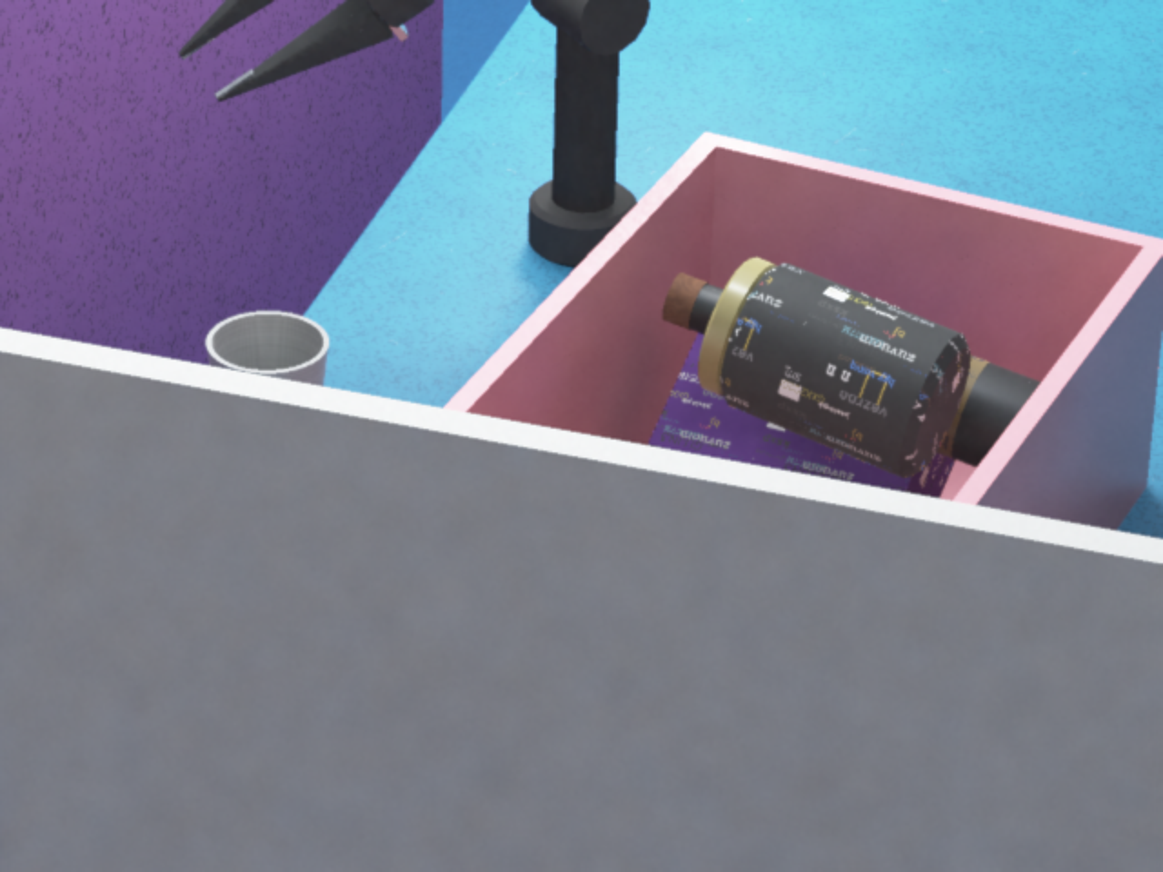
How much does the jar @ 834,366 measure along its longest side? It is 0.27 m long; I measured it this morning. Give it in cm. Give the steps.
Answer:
Real size ≈ 27.0 cm (as stated)
There's nothing to calculate: the length is 27.0 cm.
